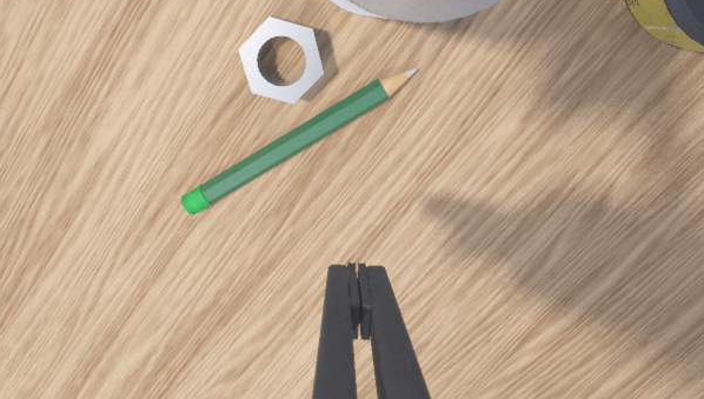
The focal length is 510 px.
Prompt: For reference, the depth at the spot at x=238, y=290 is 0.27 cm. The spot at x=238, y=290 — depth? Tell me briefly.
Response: I think there's been a mix-up: it looks like 0.27 m, not 0.27 cm.

